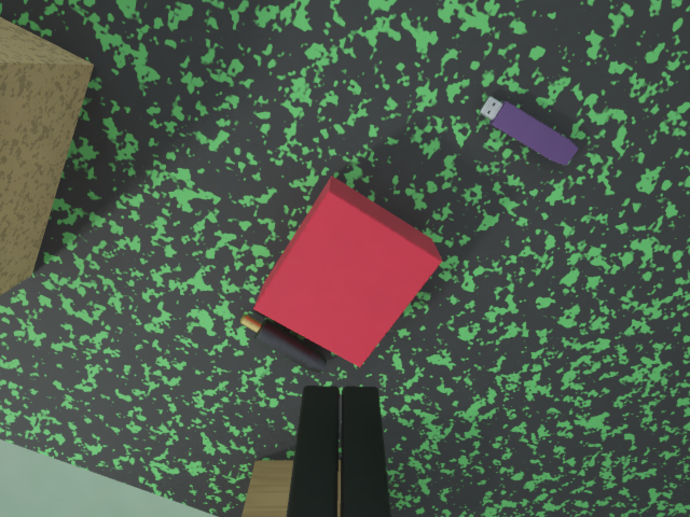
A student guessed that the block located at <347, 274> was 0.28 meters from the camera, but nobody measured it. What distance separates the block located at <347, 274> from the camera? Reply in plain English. Maybe 0.206 meters.
